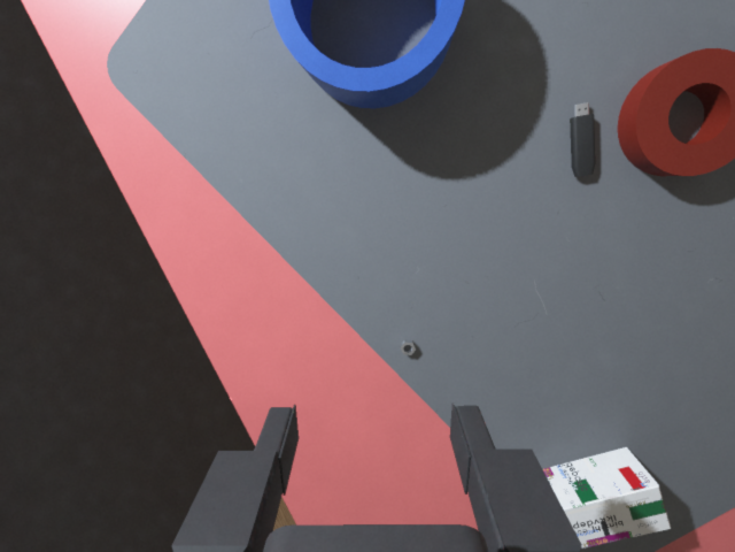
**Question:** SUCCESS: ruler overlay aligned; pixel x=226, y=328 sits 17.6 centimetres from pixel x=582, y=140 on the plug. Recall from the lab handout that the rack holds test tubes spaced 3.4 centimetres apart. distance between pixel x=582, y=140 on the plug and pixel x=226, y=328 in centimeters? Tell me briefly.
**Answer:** 17.6cm, going by the figure you gave.

